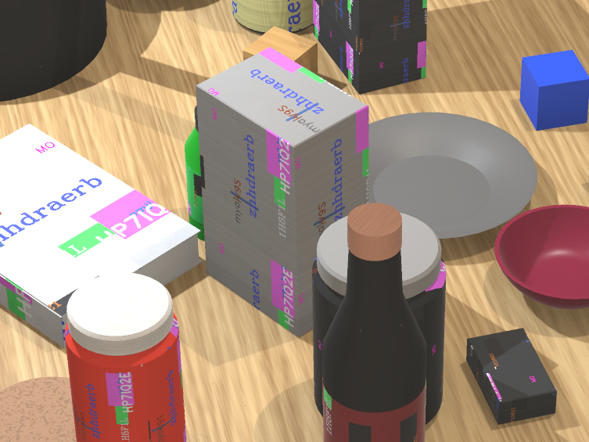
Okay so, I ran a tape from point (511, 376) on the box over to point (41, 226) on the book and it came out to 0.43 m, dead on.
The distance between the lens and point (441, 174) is 2 m.
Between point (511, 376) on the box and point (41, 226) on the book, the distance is 0.43 m.
